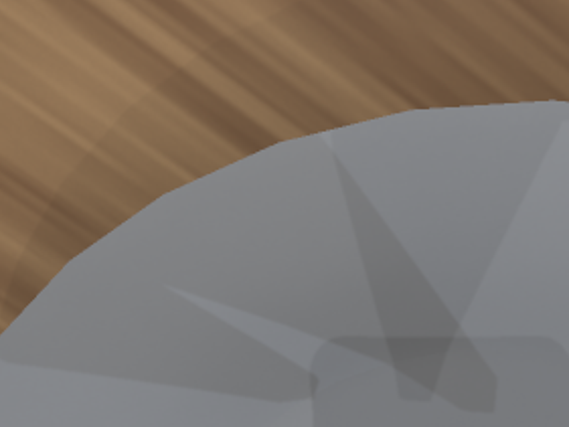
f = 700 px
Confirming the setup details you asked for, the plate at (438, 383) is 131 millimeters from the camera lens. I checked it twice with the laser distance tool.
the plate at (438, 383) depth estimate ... 131 millimeters.
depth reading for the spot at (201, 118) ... 129 millimeters.
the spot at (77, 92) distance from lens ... 132 millimeters.
